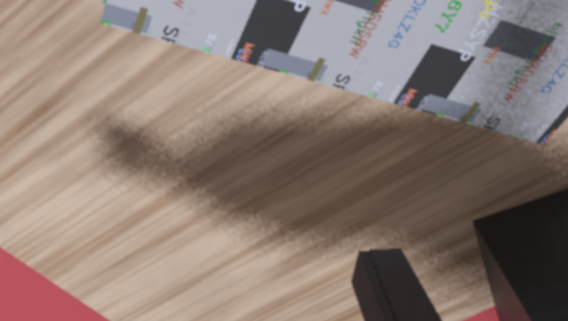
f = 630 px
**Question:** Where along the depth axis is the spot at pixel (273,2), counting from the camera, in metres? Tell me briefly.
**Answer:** The distance between the lens and the spot at pixel (273,2) is 0.198 meters.

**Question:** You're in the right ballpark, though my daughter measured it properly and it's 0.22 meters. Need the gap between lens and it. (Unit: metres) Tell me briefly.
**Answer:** The z-distance from the camera to the spot at pixel (273,2) is 0.22 meters.

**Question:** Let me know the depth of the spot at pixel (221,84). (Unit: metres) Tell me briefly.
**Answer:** Relative to the camera, the spot at pixel (221,84) sits at a depth of 0.258 meters.

